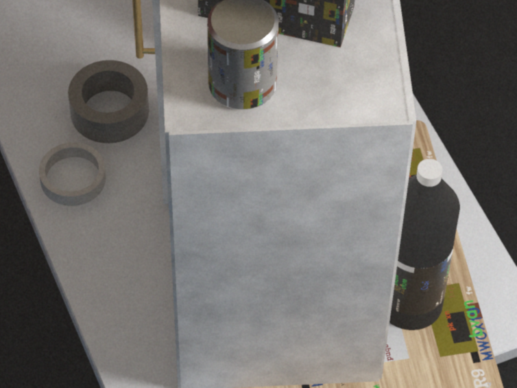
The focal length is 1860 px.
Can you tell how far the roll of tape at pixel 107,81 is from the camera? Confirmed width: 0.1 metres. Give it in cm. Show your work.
True size = 10.0 cm (from the question)
Edges: (69, 106), (147, 97)
Apparent size = √((147 - 69)² + (106 - 97)²) = 79 px
Distance from the camera = focal length · true size / apparent size = 1860 · 10.0 / 79 = 235.4 cm
